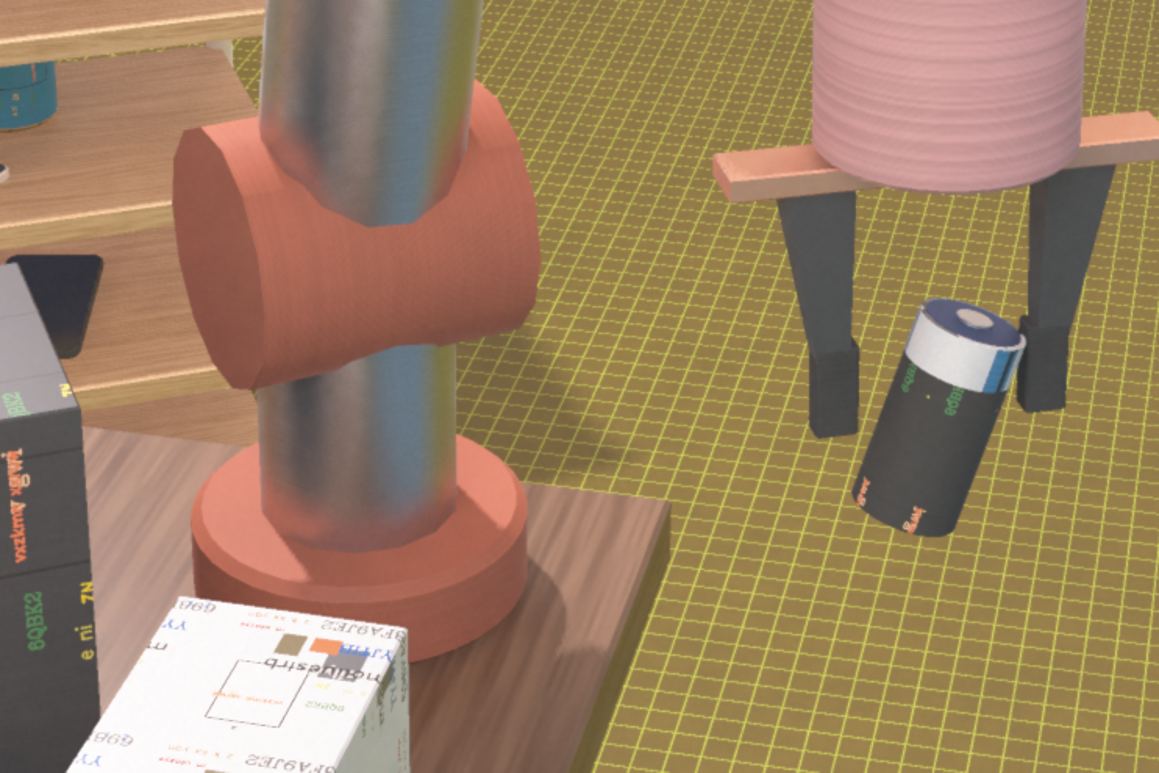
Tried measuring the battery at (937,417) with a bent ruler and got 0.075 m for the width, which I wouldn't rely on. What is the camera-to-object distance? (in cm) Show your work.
Actual span: about 2.6 cm
Endpoints: (886, 398), (990, 438)
Span in pixels = sqrt((990 - 886)^2 + (438 - 398)^2) = 111 px
Focal length: about 3070 px
Distance = focal length * actual span / span in pixels = 3070 * 2.6 / 111 = 71.9 cm
